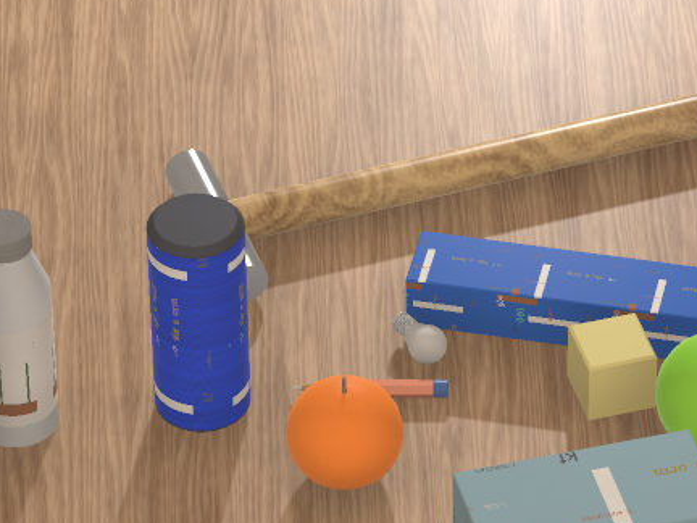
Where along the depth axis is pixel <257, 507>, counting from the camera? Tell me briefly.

Its depth is about 9.8 feet.

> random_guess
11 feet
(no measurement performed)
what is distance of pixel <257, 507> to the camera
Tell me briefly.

9.8 feet or so.

